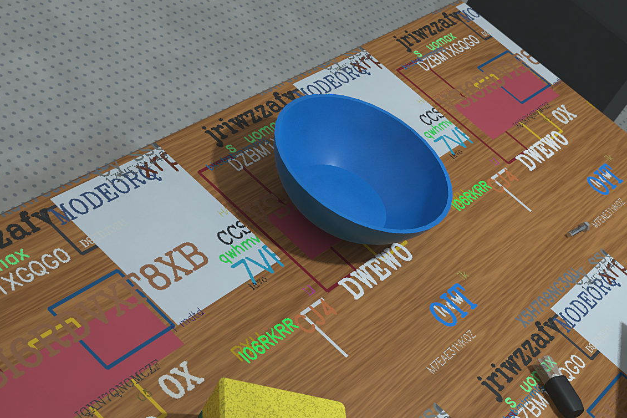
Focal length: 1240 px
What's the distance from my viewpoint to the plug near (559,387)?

737 mm.

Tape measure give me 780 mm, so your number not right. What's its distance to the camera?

780 mm.

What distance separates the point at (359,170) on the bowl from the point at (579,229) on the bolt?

182 mm.

